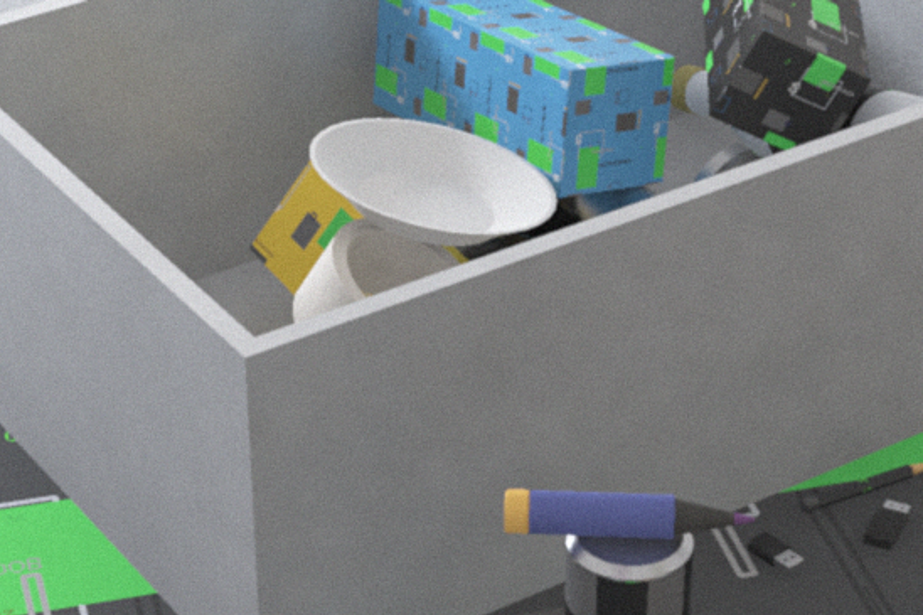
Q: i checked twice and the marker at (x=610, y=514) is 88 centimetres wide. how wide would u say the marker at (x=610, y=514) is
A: Roughly 1.7 centimetres. The 88 centimetres figure must have the wrong number or unit.
